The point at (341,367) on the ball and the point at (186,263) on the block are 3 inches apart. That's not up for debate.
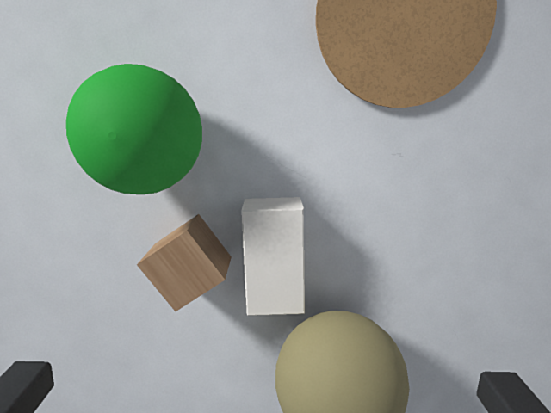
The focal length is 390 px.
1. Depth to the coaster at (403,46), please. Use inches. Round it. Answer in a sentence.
The range from the camera to the coaster at (403,46) is 7 inches.
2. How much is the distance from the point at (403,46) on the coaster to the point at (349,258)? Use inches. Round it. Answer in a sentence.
A straight line from the point at (403,46) on the coaster to the point at (349,258) would be 4 inches long.
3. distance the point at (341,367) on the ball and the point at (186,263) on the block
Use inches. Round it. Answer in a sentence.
Going straight from the point at (341,367) on the ball to the point at (186,263) on the block covers 3 inches.
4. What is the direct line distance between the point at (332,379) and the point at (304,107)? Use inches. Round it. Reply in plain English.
Straight-line distance, the point at (332,379) to the point at (304,107): 5 inches.
